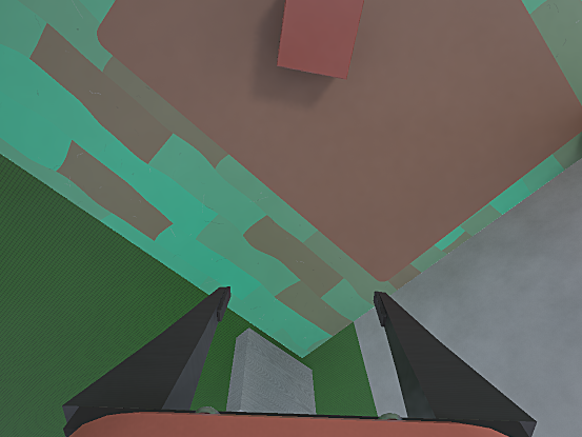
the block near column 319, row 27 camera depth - 11.2 inches.
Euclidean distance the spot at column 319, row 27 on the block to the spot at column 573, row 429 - 20.6 inches.
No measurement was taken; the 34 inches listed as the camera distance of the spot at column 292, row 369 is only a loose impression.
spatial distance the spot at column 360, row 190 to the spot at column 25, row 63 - 13.8 inches.
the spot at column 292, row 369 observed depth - 64.4 inches.
